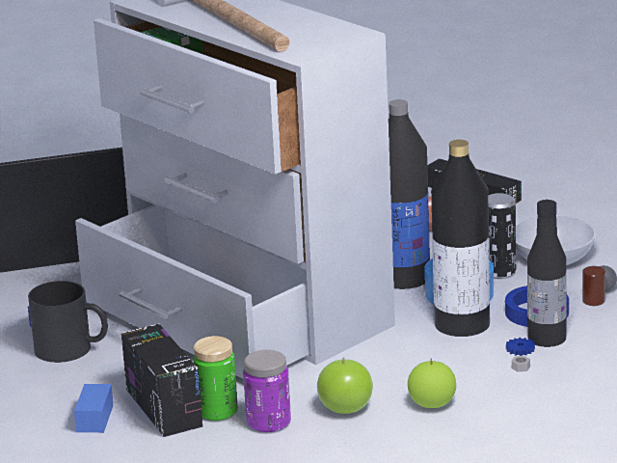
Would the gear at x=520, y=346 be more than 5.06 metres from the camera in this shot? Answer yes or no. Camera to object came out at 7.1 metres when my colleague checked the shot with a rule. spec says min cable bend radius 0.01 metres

yes

